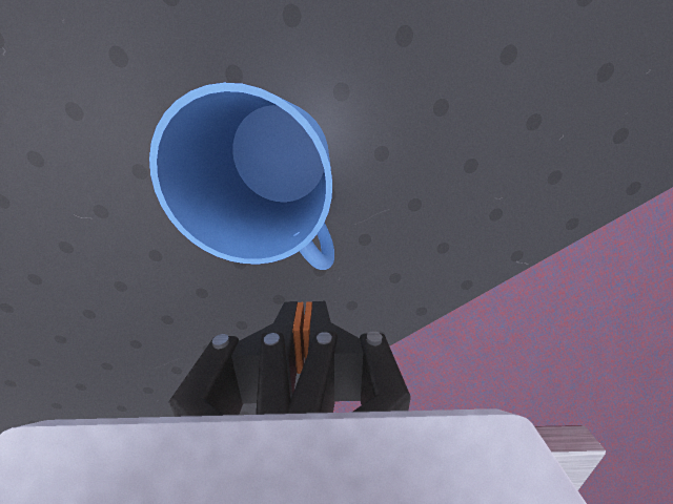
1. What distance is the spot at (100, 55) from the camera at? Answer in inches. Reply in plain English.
Approximately 7.5 inches.
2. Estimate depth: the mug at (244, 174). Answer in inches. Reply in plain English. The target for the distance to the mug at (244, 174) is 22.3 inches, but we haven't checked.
Depth: 9 inches.
